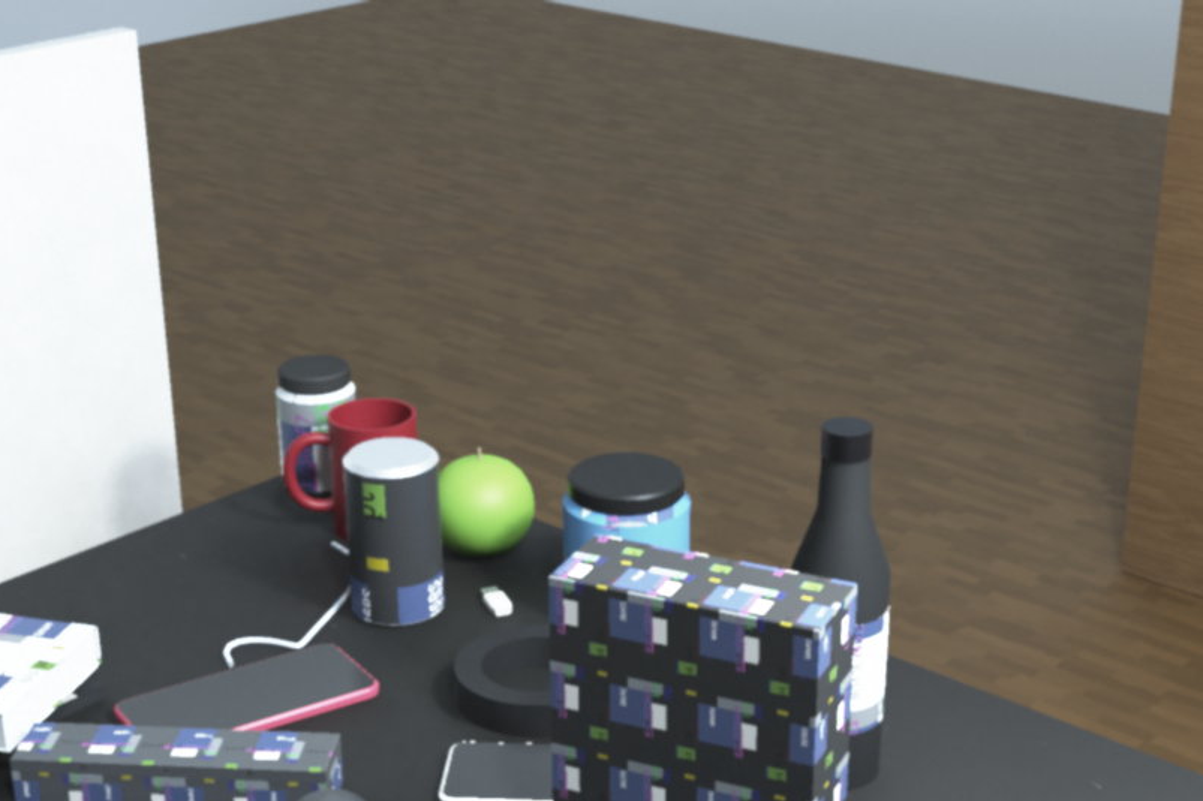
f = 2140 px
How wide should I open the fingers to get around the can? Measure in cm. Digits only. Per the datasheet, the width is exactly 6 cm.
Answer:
6
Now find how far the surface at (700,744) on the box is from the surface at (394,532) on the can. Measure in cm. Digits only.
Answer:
39.4
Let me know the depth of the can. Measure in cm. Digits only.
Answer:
138.3
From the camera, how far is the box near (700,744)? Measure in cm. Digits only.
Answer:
105.3
